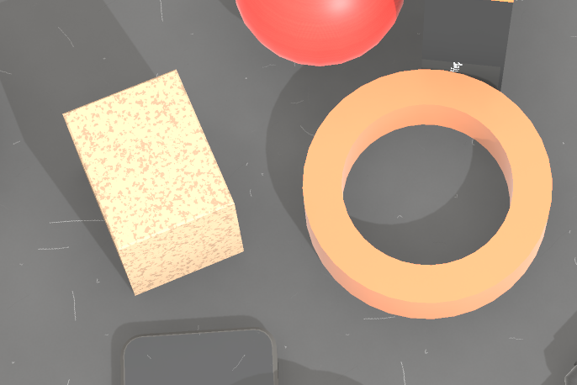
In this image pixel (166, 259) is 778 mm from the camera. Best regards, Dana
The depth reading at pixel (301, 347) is 792 mm.
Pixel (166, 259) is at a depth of 778 mm.
